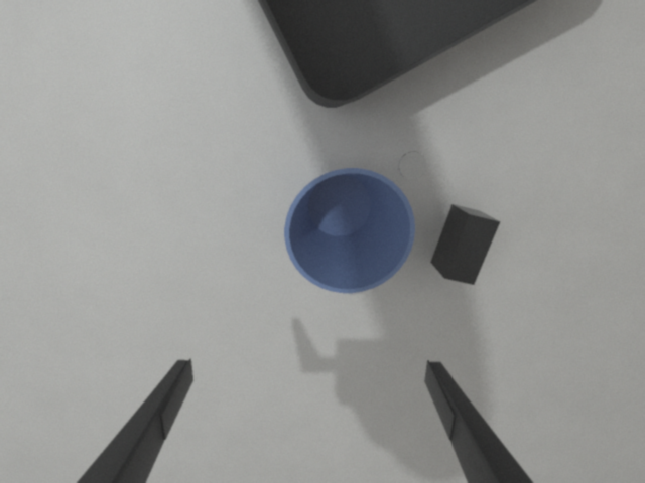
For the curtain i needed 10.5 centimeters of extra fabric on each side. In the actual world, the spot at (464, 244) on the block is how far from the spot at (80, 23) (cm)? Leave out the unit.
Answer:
30.7
